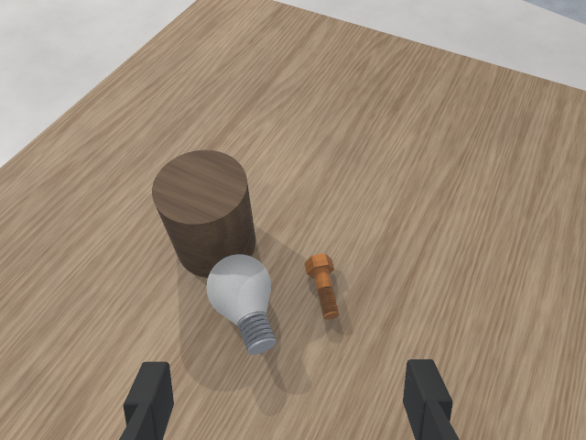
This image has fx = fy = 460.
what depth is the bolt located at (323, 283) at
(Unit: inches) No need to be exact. 9 inches.
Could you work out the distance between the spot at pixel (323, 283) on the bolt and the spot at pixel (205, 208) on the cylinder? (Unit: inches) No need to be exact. 3 inches.
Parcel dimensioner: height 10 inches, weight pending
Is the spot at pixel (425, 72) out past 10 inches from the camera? Yep.
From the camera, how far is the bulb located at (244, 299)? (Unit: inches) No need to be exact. 8 inches.
